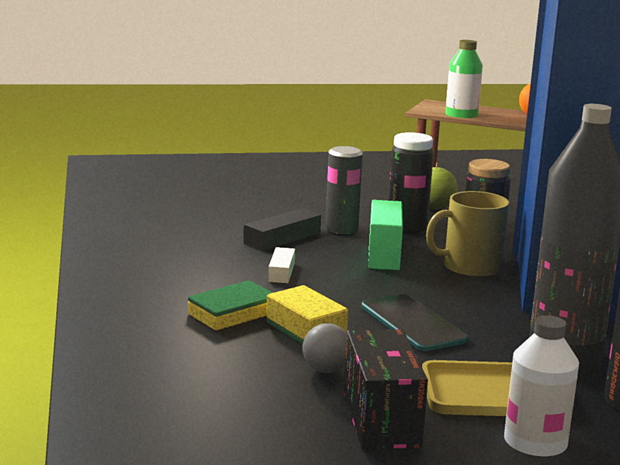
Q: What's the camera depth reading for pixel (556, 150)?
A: 131.7 cm
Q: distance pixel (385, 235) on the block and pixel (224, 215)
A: 33.7 cm
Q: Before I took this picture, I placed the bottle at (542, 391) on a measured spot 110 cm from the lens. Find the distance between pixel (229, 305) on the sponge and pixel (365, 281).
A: 25.9 cm
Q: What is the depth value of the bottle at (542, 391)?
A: 110 cm
